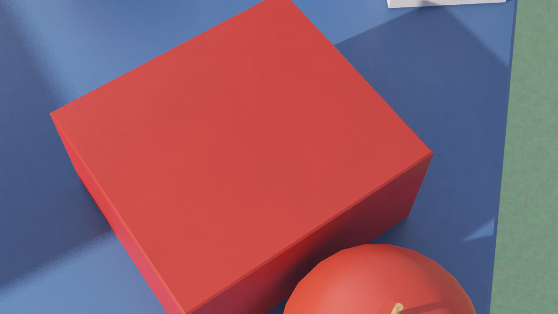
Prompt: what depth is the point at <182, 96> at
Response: 29 cm.

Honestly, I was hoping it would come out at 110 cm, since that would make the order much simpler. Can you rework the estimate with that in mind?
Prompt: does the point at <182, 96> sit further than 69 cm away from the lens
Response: Nope.

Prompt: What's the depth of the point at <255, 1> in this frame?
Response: 38 cm.

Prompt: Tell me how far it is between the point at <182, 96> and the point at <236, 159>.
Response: 4 cm.

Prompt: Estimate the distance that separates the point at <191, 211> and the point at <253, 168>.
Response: 3 cm.

